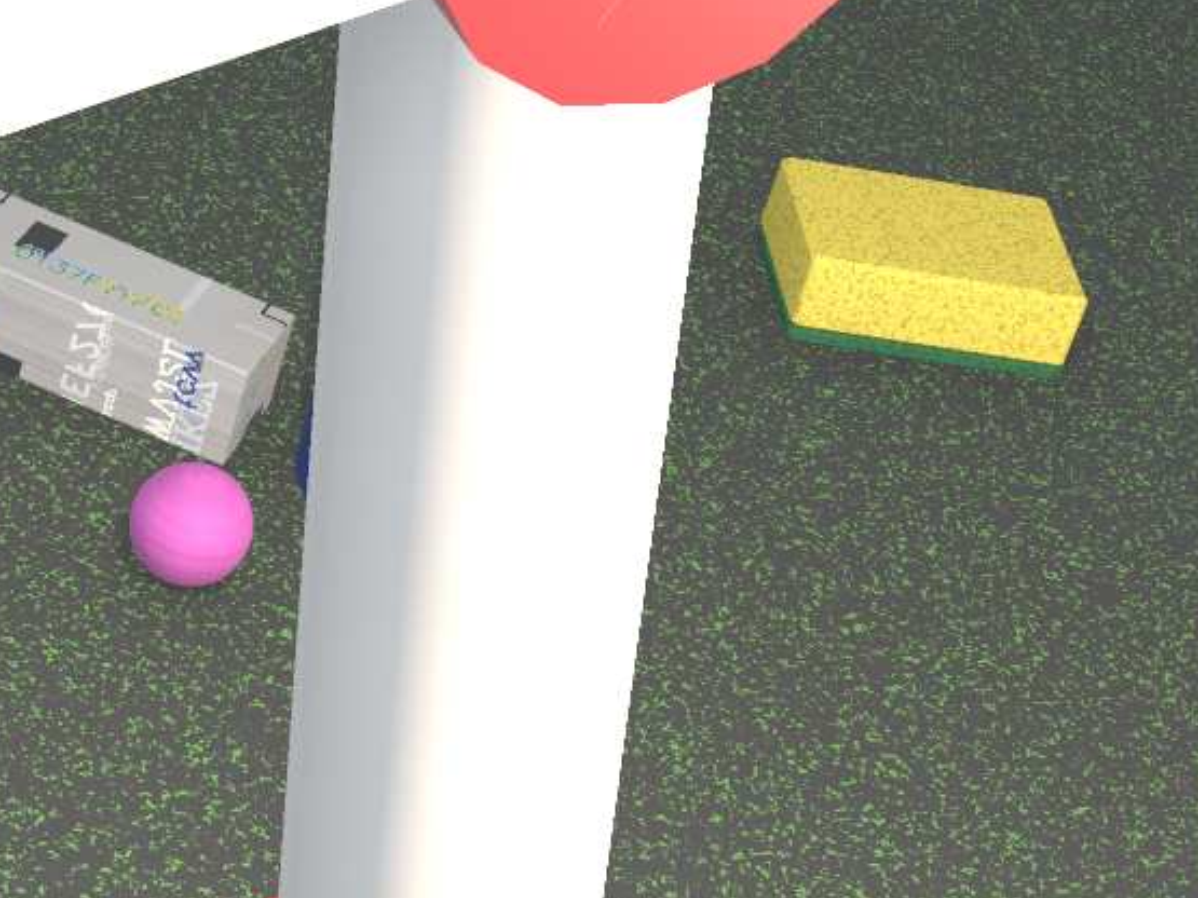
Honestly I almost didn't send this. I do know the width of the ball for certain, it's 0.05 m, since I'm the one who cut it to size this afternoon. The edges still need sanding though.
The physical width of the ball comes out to 0.05 m.
